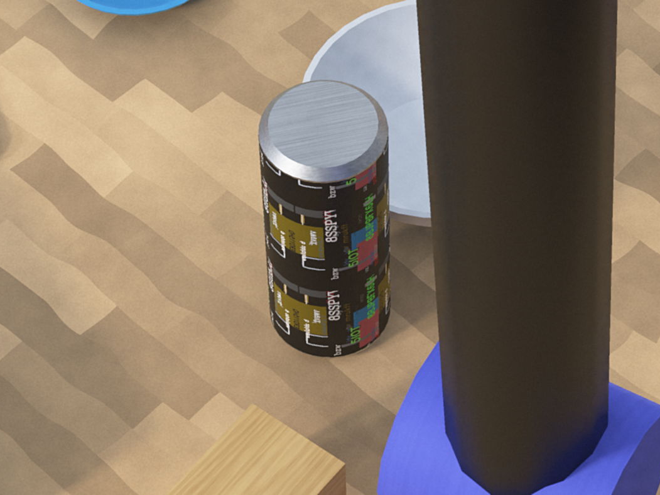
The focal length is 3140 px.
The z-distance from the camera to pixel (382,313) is 136 cm.
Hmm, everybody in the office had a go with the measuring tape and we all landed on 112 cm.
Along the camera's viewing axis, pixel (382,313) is 112 cm out.
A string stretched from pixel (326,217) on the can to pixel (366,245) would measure 3 cm.
